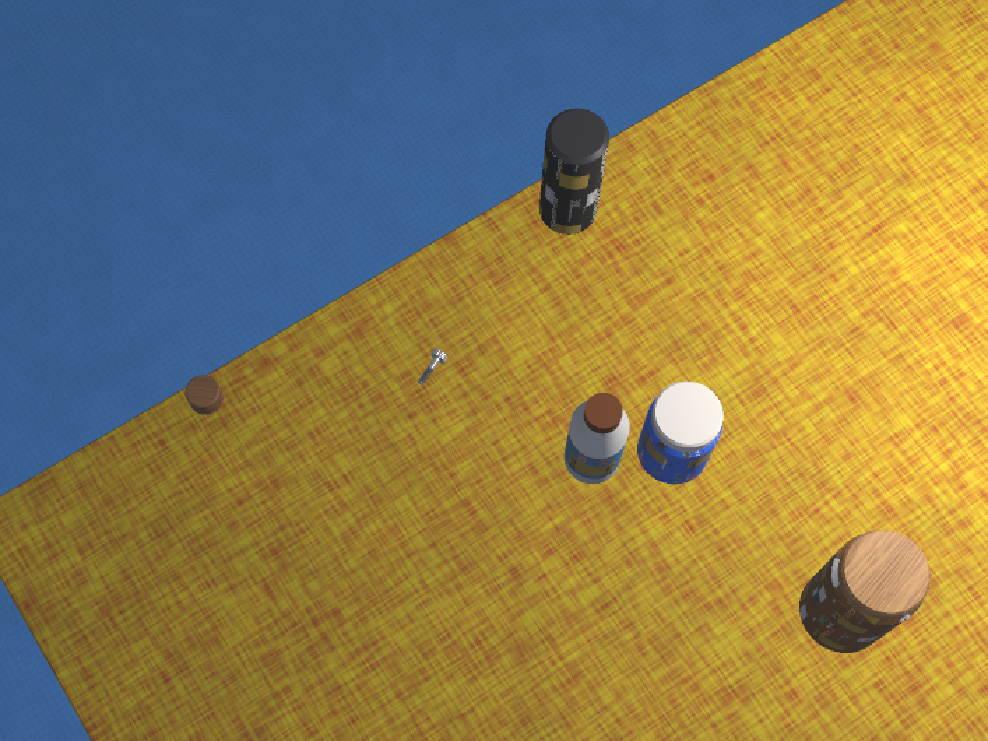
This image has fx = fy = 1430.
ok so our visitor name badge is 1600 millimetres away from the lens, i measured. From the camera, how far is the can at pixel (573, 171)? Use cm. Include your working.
Real size ~ 5.1 cm
Edges: (542, 168), (602, 174)
Size in pixels = sqrt((602 - 542)**2 + (174 - 168)**2) = 60 px
Depth = focal length * real size / size in pixels = 1430 * 5.1 / 60 = 121.5 cm
